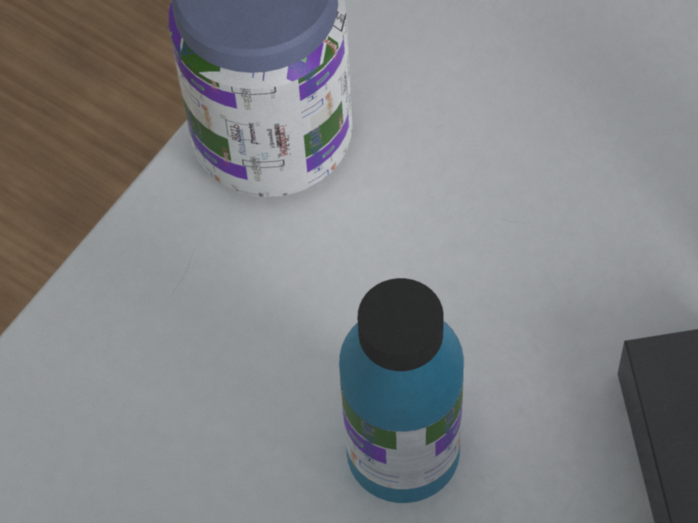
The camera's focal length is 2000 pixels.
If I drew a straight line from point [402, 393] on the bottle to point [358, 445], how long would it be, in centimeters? 5.4
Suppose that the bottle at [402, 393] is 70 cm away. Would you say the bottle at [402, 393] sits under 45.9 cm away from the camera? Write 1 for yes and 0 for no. 0
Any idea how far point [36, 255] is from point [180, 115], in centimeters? 17.3
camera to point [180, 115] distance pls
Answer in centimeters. 167.6
